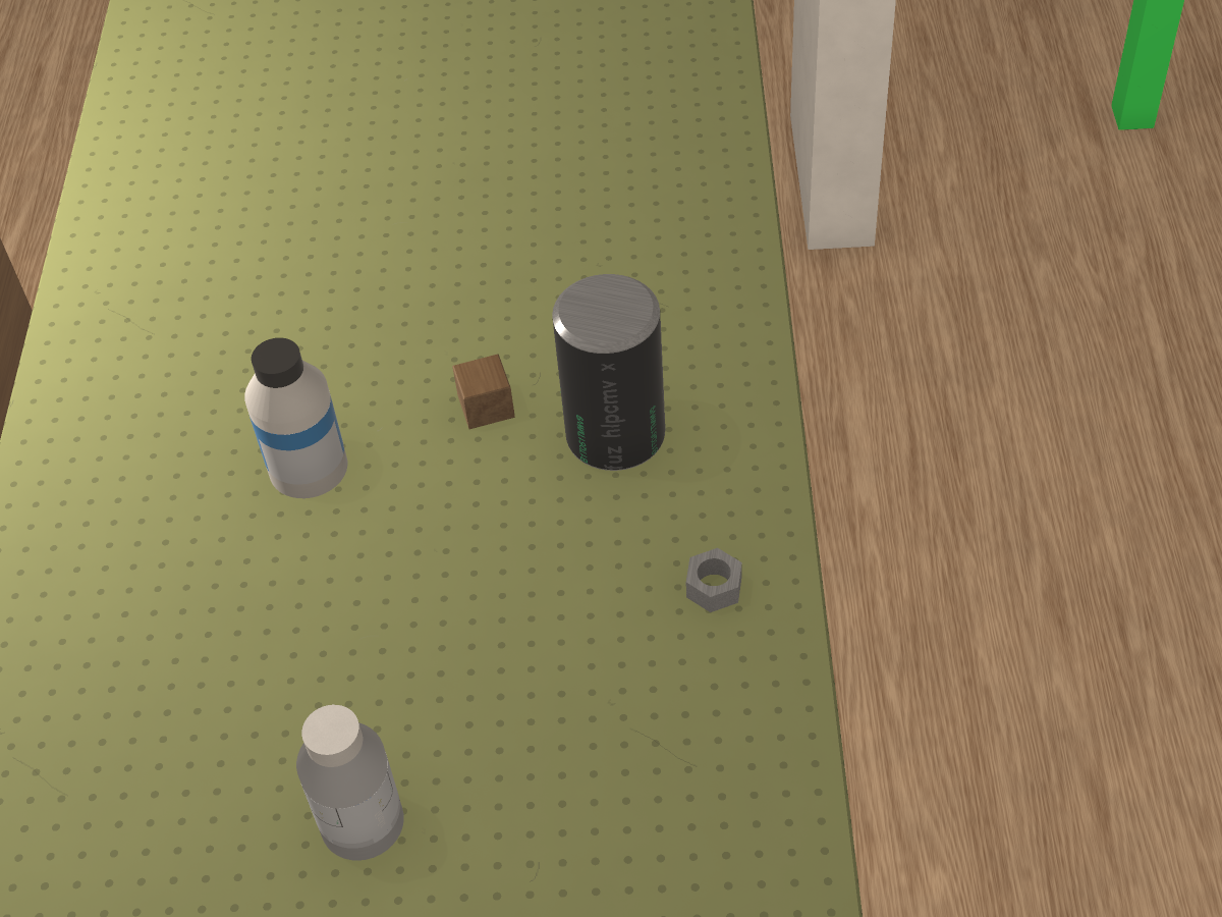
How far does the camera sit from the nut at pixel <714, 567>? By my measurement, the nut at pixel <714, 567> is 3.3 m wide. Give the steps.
3.3 m can't be right, so I'll go by the picture.
True size ≈ 3.3 cm
Edges: (686, 580), (740, 580)
Size in pixels = 740 − 686 = 54 px
Focal length ≈ 1780 px
Depth = focal length × true size / size in pixels = 1780 × 3.3 / 54 = 108.8 cm
